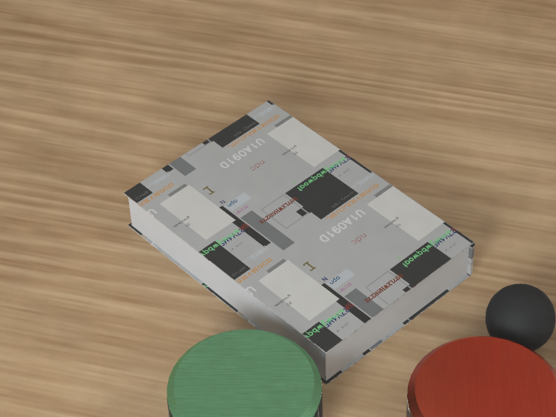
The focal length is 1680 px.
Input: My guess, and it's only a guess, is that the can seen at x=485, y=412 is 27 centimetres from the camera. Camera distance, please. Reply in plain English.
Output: The camera is 89.4 centimetres from the can seen at x=485, y=412.
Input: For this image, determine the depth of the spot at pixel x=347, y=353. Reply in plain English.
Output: The spot at pixel x=347, y=353 sits about 95.7 centimetres away.
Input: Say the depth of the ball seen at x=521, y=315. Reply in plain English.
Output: It's about 94.1 centimetres away.
